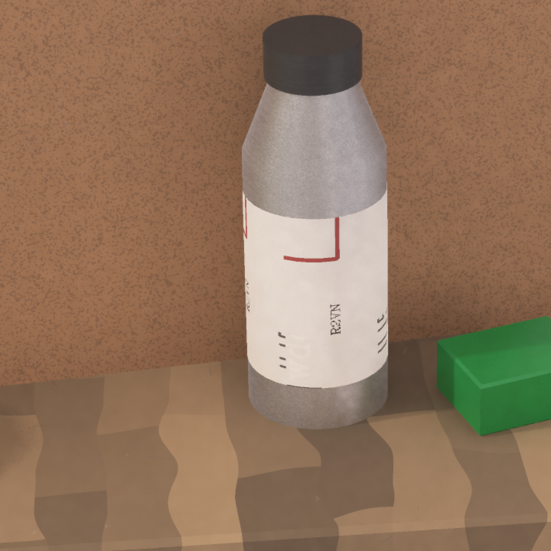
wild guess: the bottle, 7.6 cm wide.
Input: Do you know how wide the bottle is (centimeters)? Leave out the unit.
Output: 4.4
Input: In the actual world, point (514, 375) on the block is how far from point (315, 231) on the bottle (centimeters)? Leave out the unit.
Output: 8
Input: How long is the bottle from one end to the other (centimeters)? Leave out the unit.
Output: 13.1
